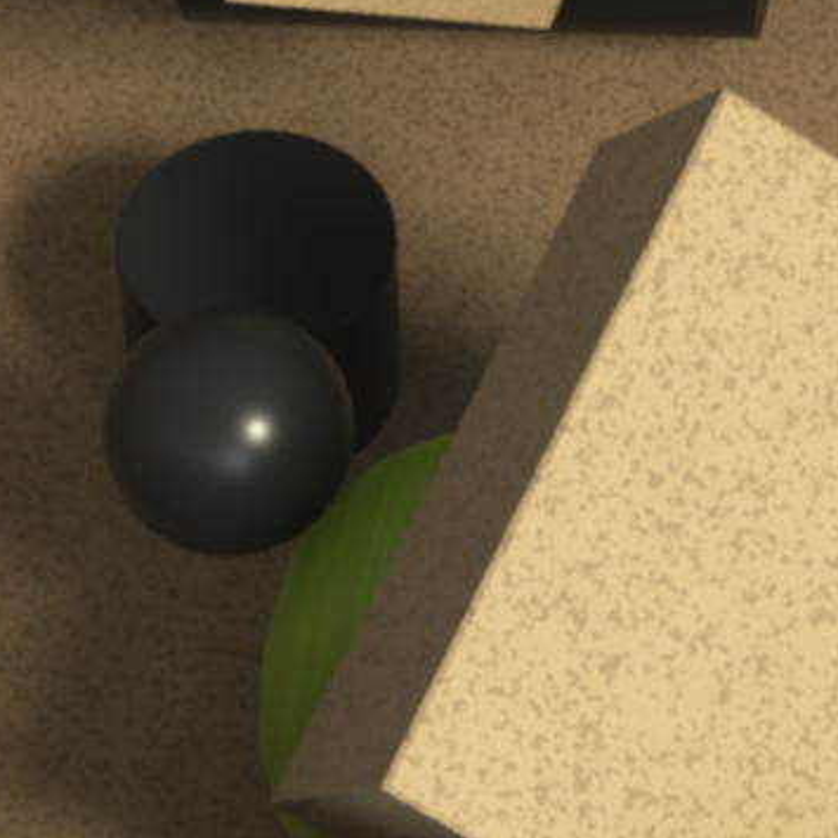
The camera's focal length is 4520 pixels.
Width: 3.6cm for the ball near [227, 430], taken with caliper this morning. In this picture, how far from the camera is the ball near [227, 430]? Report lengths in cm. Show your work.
Actual size = 3.6 cm (given)
Opposite edges: (102, 430), (352, 430)
Size in the image = 352 - 102 = 250 px
Distance = focal length · actual size / size in the image = 4520 · 3.6 / 250 = 65.1 cm
